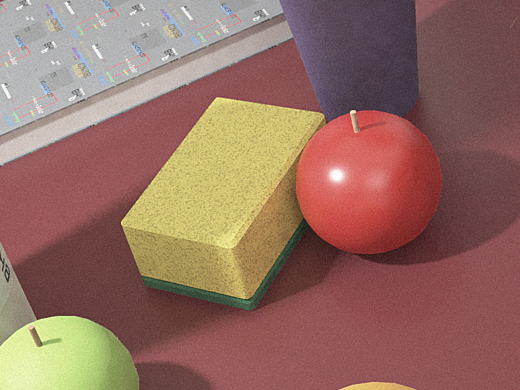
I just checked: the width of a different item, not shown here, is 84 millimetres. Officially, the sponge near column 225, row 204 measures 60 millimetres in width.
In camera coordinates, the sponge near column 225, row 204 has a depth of 525 millimetres.
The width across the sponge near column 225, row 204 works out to 60 millimetres.
